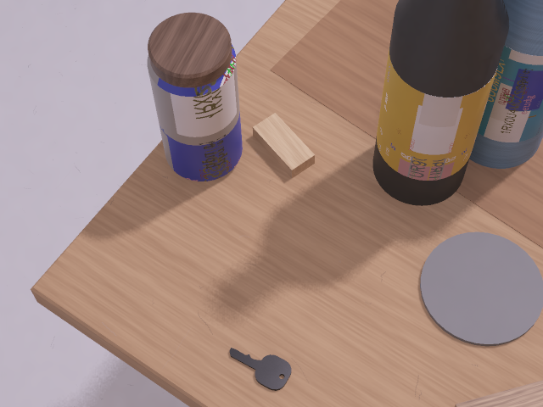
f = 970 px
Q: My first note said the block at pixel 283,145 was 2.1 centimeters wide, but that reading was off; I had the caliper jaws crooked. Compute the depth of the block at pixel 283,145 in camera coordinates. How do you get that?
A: True size: about 2.7 cm
Opposite edges: (272, 155), (295, 133)
Size in the image = sqrt((295 - 272)^2 + (155 - 133)^2) = 32 px
Depth = focal length * true size / size in the image = 970 * 2.7 / 32 = 81.8 cm
